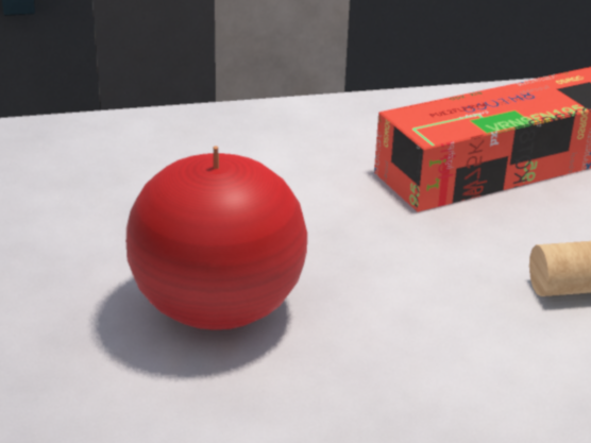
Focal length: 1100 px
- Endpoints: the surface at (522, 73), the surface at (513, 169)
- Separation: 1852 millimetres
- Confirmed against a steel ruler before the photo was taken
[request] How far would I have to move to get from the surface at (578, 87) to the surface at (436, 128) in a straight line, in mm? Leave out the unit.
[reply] 89
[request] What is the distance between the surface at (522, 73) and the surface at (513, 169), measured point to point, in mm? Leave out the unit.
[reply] 1852
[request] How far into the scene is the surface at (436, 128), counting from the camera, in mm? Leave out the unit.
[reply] 511
